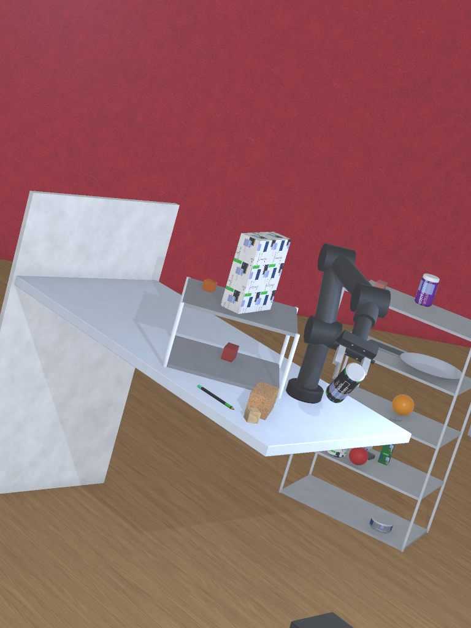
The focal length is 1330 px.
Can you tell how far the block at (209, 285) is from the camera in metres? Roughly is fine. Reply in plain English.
The scene depth at the block at (209, 285) is 3.8 meters.
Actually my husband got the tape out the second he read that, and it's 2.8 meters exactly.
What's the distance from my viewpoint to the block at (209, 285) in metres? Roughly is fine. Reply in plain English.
The block at (209, 285) is at a depth of 2.8 meters.
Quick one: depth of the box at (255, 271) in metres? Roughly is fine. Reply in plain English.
The scene depth at the box at (255, 271) is 2.7 meters.
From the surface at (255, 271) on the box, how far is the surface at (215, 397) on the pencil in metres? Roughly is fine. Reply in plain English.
A straight line from the surface at (255, 271) on the box to the surface at (215, 397) on the pencil would be 0.3 meters long.
